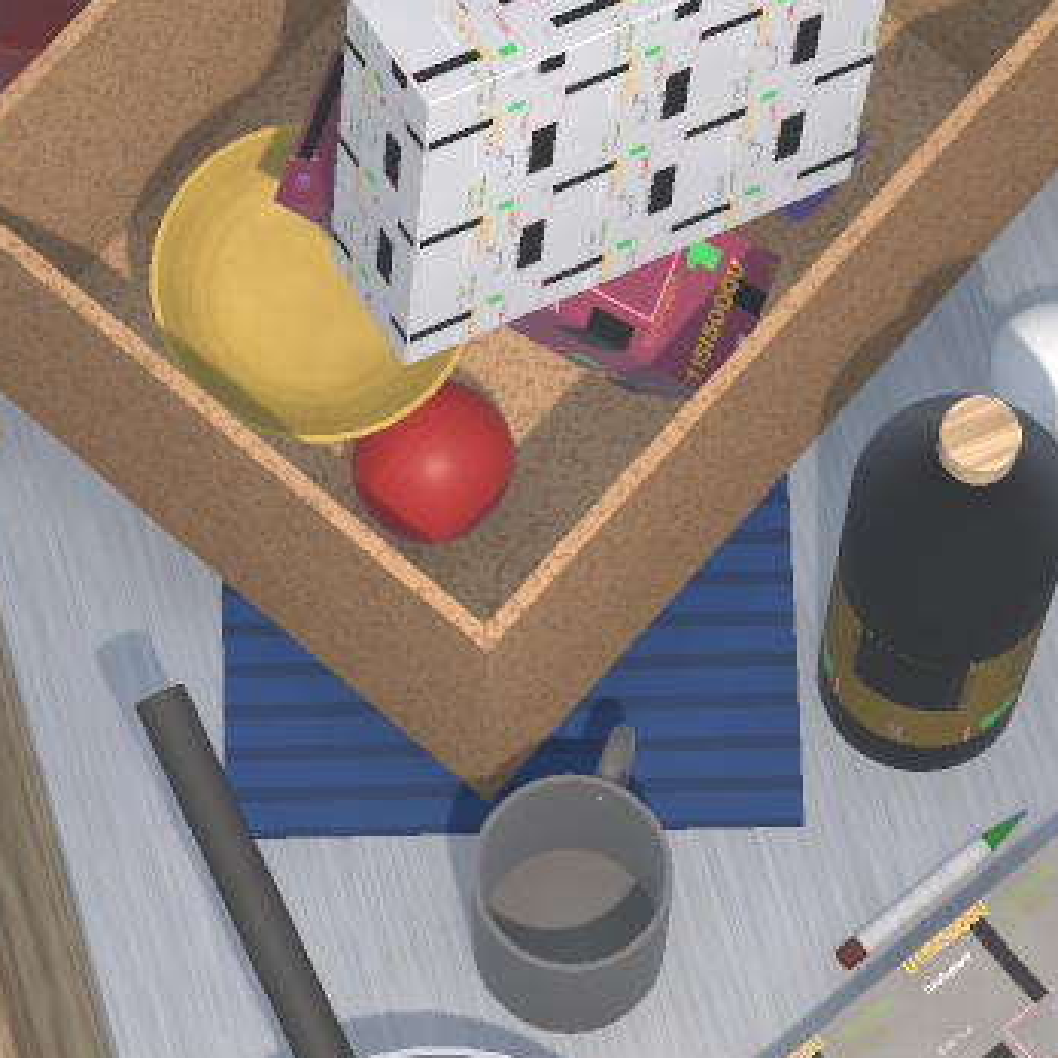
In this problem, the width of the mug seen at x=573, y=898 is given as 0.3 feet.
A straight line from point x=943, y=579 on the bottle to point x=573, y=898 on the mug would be 1 foot long.
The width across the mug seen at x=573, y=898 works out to 0.3 feet.
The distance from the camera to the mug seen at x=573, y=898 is 7.9 feet.
